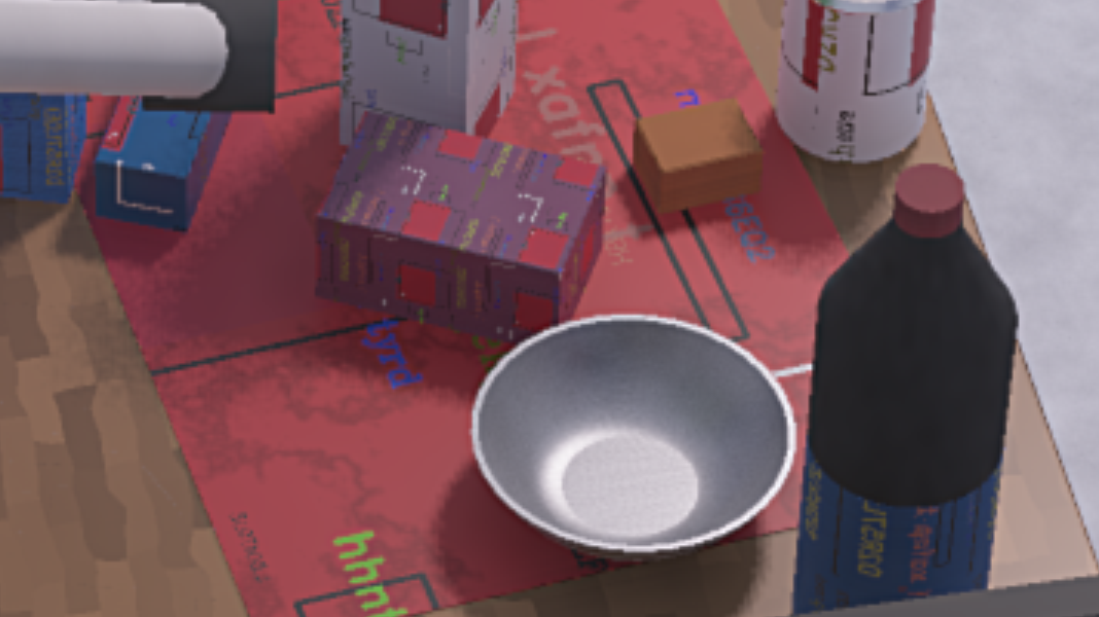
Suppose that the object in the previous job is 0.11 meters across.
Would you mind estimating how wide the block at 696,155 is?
About 0.06 meters
